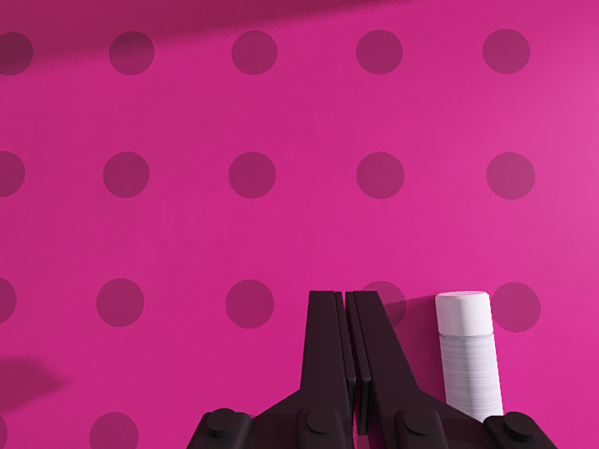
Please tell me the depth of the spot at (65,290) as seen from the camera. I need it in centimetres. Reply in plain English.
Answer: Its depth is about 16.1 cm.
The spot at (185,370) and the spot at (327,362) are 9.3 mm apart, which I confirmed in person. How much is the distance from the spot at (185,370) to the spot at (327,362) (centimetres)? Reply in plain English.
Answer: Roughly 9.3 cm. The 9.3 mm figure must have the wrong number or unit.
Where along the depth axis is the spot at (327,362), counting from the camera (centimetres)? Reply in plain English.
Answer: The camera is 8.2 cm from the spot at (327,362).
